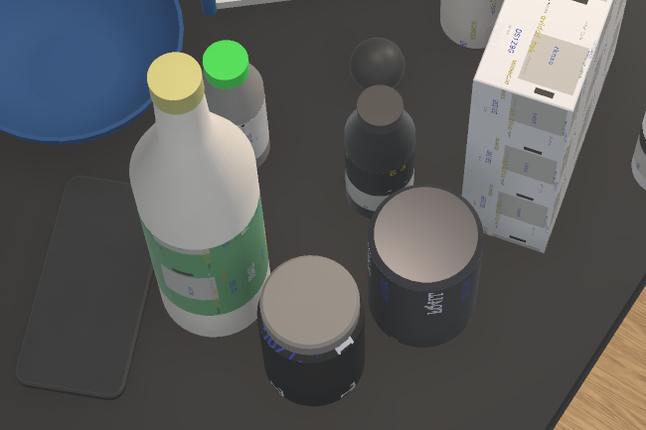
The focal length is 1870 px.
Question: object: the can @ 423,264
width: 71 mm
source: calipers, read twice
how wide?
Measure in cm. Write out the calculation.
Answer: True size ≈ 7.1 cm (given)
There's nothing to calculate: the width is 7.1 cm.
